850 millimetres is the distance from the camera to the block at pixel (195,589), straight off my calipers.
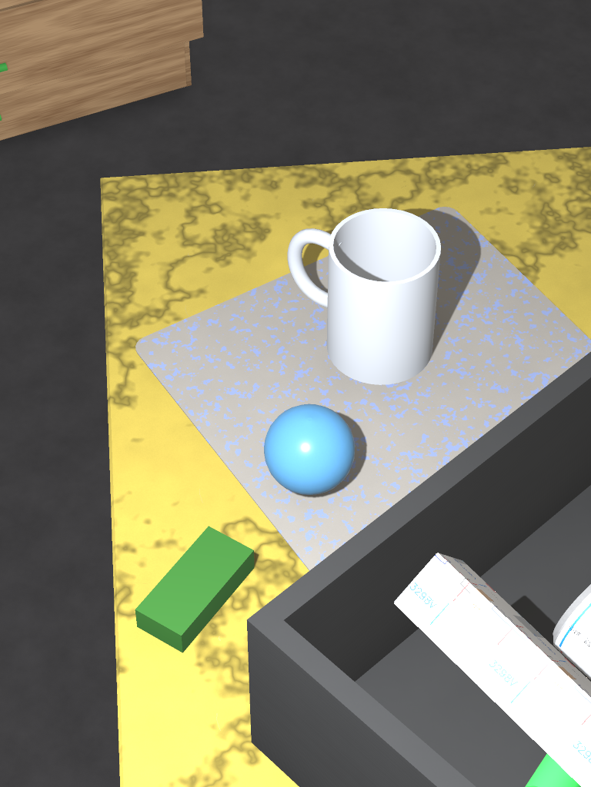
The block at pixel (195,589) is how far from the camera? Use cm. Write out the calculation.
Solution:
Distance = 85.0 cm (your figure)
No estimate is needed, so the answer is 85.0 cm.
